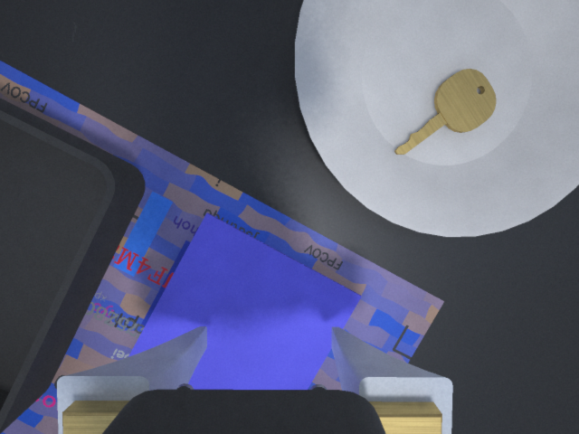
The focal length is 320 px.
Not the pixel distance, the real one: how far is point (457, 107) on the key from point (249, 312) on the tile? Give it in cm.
It comes to 14.4cm.

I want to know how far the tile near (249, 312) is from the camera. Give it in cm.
I'd estimate 16.4cm.

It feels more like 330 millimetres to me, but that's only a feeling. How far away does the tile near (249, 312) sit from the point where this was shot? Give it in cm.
The tile near (249, 312) sits about 16.4cm away.

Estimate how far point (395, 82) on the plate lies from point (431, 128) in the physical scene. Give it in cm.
About 2.8cm.

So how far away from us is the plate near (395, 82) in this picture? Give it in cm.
Roughly 15.7cm.

